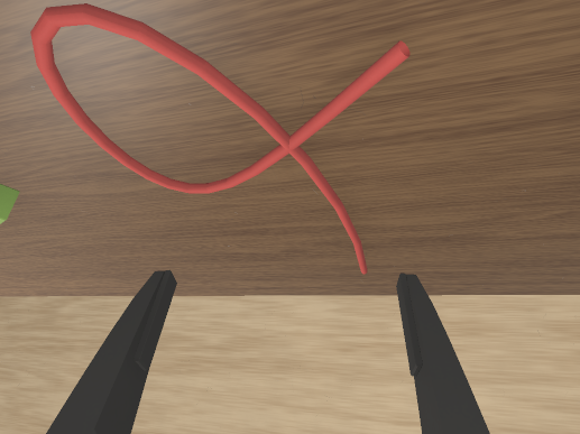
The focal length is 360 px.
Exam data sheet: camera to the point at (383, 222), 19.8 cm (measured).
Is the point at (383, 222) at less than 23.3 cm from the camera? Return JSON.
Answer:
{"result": true}
